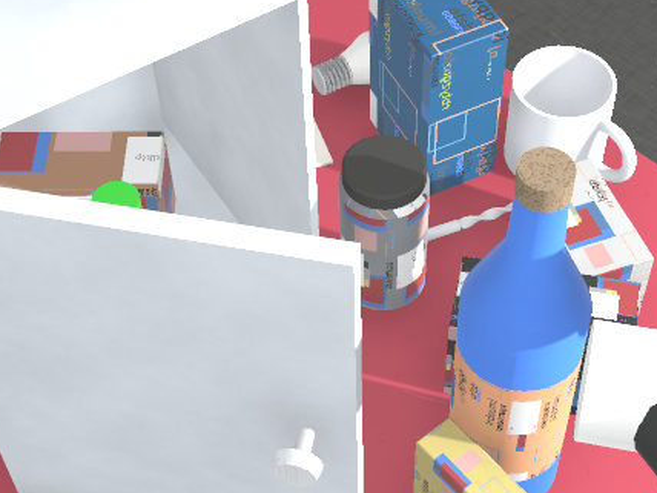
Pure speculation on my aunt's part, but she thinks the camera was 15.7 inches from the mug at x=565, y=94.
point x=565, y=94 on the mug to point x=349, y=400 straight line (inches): 18.1
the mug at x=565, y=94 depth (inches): 42.9
